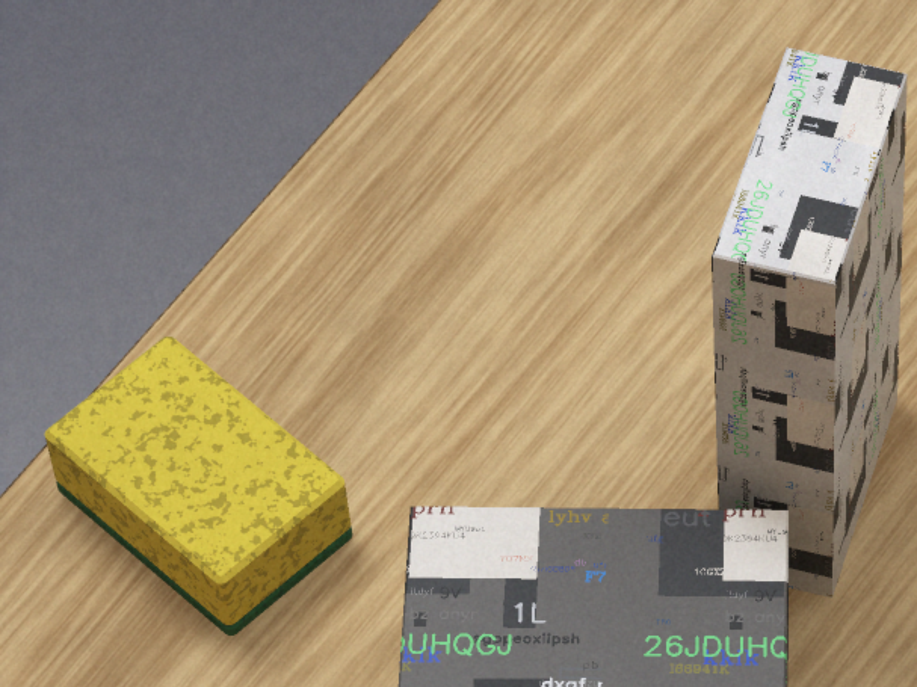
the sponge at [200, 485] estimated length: 0.1 meters
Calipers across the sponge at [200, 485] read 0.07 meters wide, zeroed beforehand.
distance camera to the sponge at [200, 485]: 1.65 meters
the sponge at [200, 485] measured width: 0.07 meters
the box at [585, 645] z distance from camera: 1.59 meters
